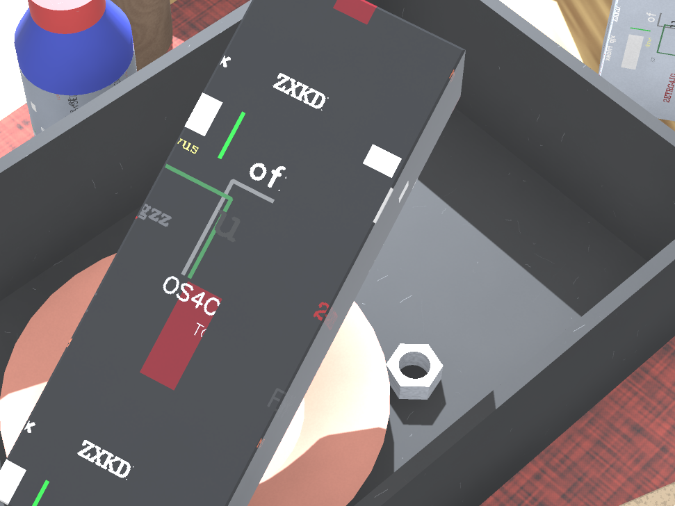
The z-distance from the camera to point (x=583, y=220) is 26.1 inches.
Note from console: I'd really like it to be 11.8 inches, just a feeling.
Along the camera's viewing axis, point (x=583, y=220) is 26.1 inches out.
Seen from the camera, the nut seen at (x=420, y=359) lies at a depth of 24.2 inches.
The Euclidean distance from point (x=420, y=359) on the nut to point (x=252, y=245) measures 5.6 inches.
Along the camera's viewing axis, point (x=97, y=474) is 19.2 inches out.
